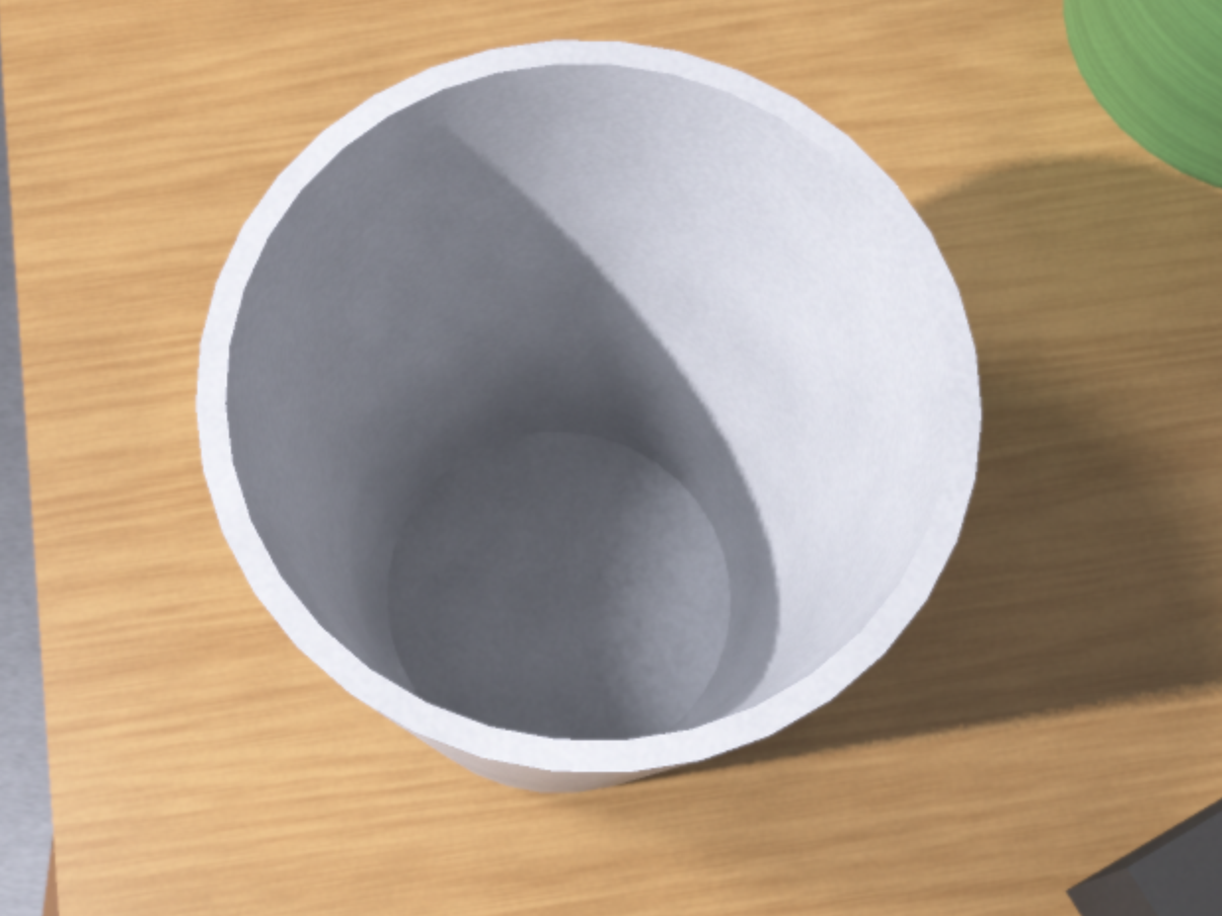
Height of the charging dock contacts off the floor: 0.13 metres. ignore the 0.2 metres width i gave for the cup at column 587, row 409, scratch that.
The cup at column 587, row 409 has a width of 0.08 metres.
